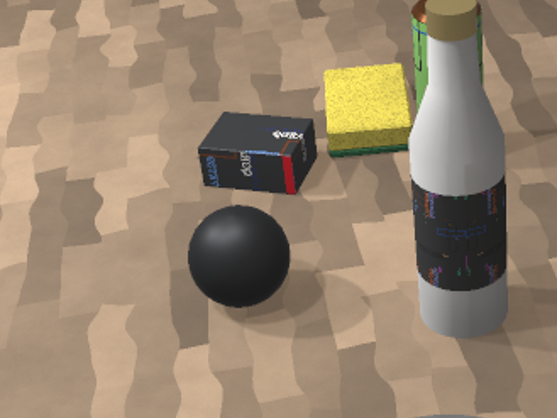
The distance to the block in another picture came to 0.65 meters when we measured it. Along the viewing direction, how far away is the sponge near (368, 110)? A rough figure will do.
Approximately 1.06 meters.
